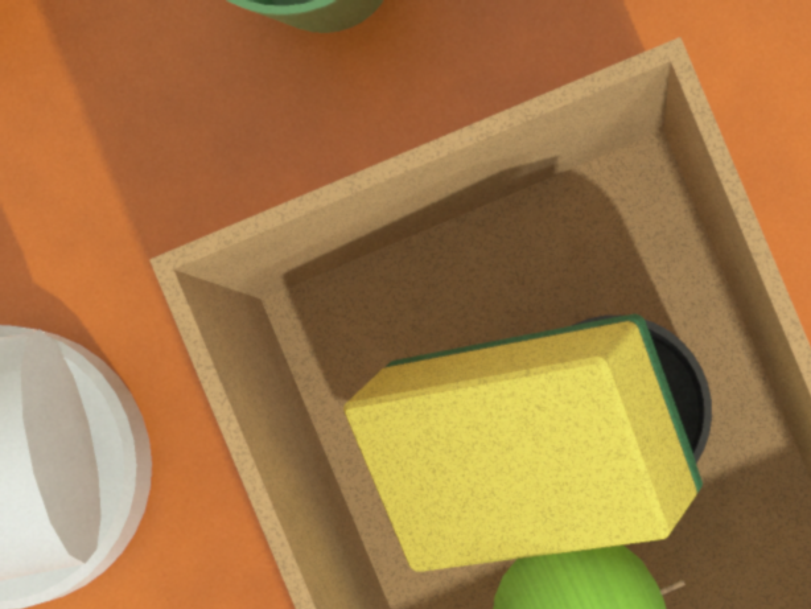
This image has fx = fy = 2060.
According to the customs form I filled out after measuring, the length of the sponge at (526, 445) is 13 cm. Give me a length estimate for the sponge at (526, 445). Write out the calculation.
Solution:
Physical size: about 13.0 cm (your figure)
Answer: 13.0 cm
